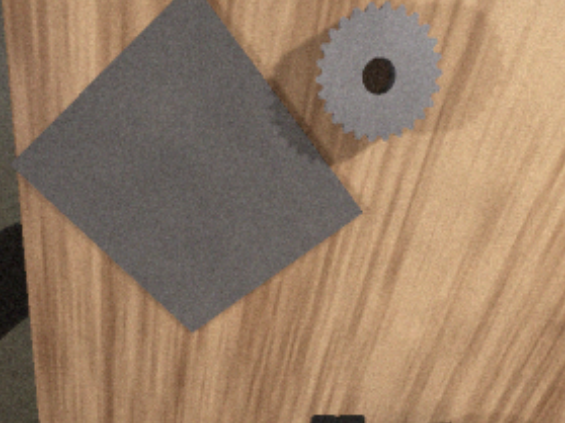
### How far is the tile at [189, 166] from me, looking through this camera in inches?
Close to 7 inches.

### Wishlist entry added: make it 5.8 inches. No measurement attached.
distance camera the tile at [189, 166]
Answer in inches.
Around 7 inches.

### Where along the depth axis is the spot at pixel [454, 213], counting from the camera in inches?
About 6.9 inches.

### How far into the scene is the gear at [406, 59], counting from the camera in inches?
Estimated at 5.7 inches.

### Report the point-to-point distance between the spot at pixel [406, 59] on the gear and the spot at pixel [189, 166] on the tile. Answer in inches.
They're about 3.6 inches apart.

